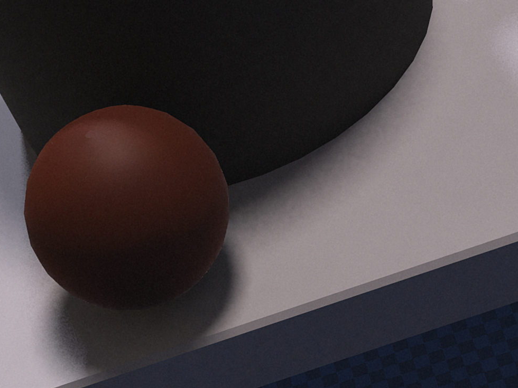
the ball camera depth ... 57.7 centimetres
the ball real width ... 6.5 centimetres
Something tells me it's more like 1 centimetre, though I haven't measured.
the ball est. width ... 6.5 centimetres
